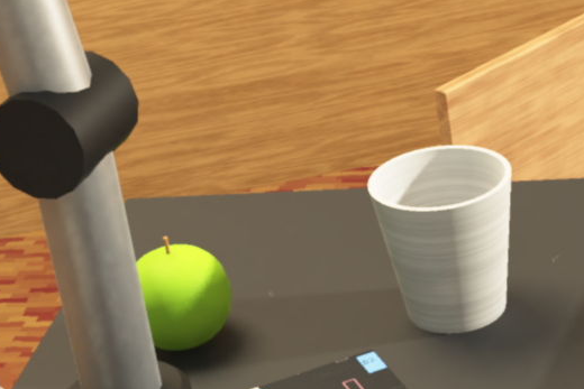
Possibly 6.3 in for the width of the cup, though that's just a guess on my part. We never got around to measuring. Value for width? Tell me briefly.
The width of the cup is 2.7 in.
